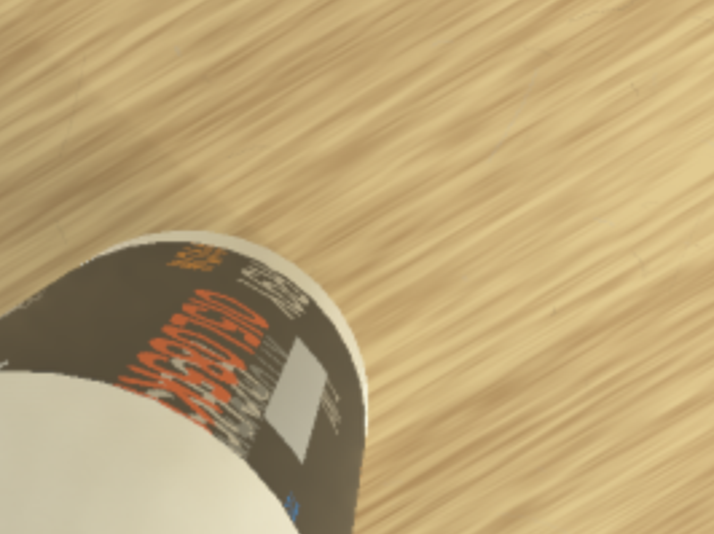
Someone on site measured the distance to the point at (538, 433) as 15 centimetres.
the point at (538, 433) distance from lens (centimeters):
15
